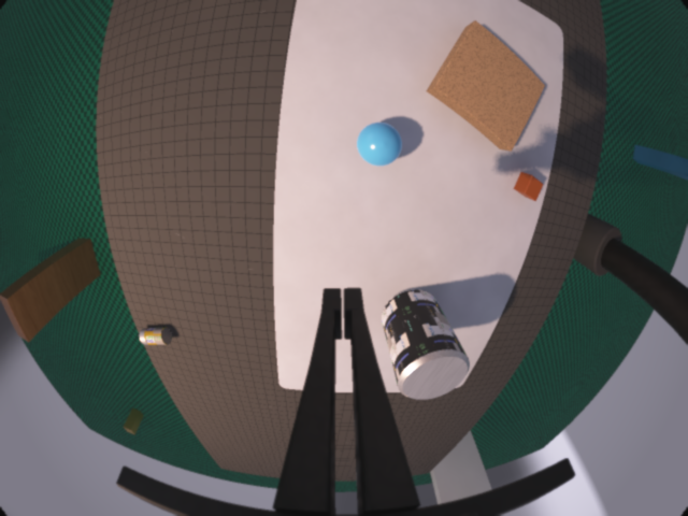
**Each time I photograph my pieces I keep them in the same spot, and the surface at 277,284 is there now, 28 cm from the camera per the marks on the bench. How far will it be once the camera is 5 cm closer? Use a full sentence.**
Going by the figure you gave, it's 23 cm.

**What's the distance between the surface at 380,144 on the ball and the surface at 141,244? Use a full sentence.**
A string stretched from the surface at 380,144 on the ball to the surface at 141,244 would measure 29 cm.

